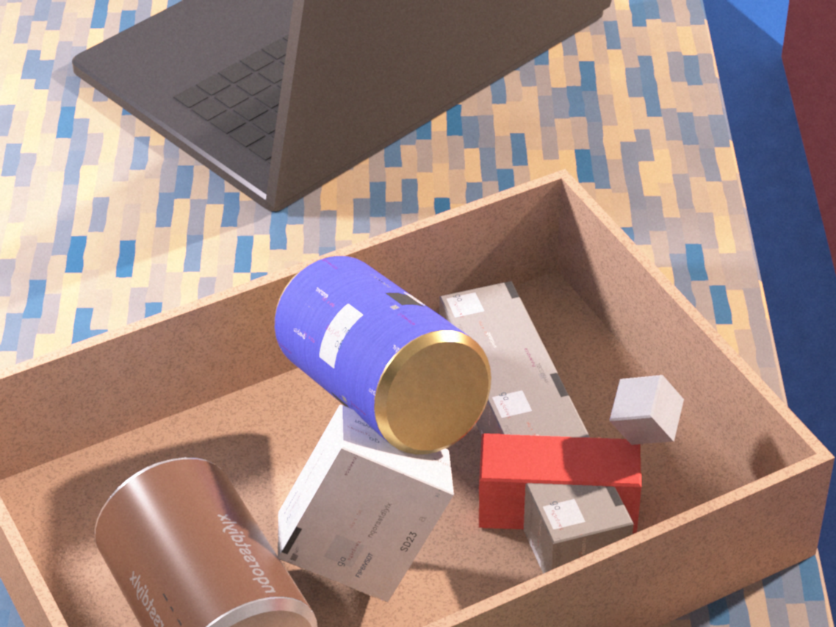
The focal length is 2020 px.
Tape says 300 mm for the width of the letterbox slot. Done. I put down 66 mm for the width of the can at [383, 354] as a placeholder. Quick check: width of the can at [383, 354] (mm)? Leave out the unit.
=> 64
